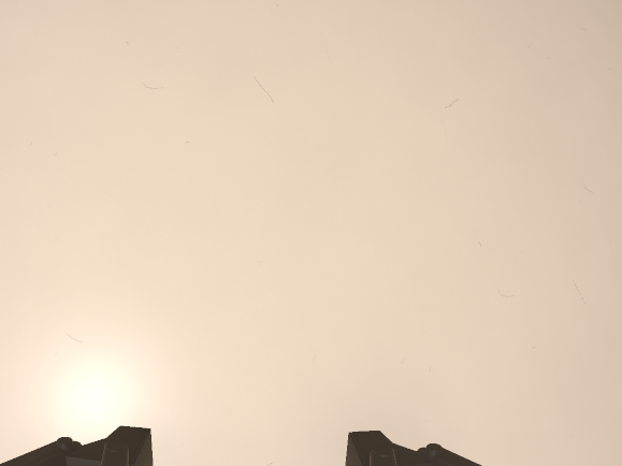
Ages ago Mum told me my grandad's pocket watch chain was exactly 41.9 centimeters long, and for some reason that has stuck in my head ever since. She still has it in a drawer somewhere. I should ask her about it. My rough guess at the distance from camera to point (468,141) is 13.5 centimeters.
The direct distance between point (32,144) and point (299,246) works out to 10.1 centimeters.
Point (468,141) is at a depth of 17.3 centimeters.
